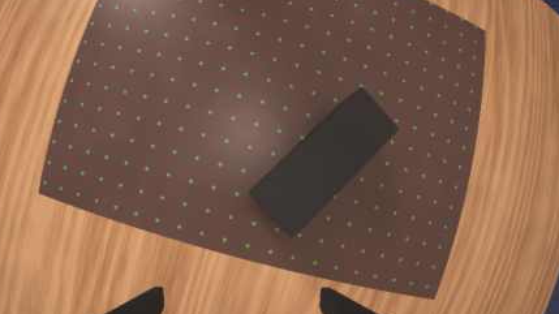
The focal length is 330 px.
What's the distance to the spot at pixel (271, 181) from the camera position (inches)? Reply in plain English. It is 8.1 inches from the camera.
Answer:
You said it's 8.1 inches.
